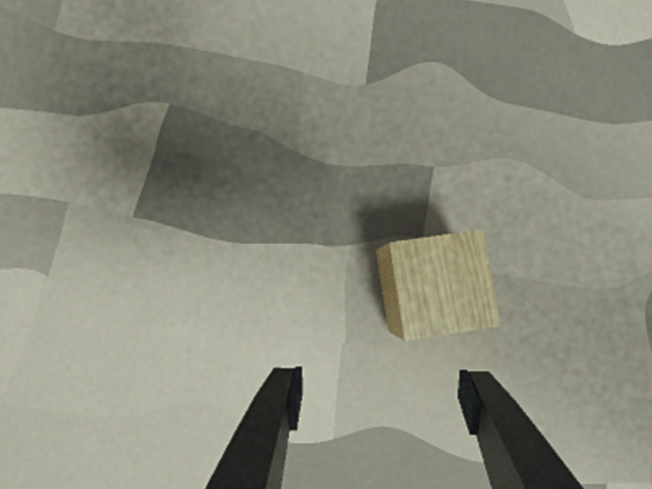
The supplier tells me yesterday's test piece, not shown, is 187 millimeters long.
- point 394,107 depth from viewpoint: 321 millimeters.
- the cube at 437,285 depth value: 258 millimeters.
